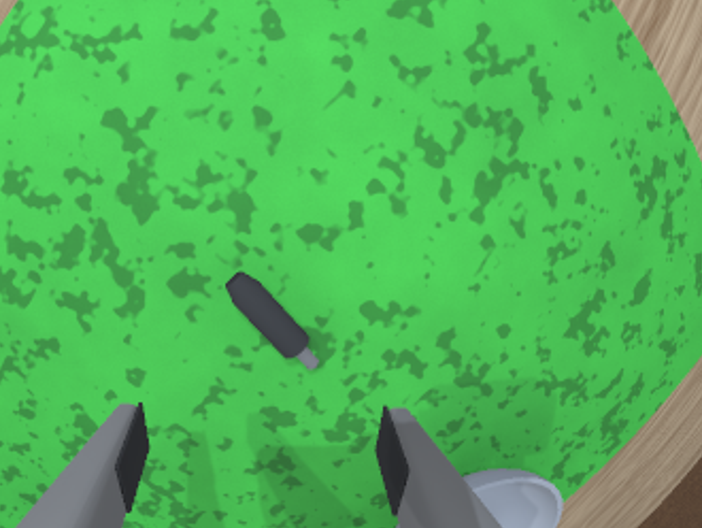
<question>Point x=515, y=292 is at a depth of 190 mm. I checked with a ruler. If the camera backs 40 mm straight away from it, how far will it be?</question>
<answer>230 mm</answer>
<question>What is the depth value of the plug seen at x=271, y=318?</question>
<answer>~159 mm</answer>
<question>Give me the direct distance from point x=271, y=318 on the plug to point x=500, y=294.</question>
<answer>~96 mm</answer>
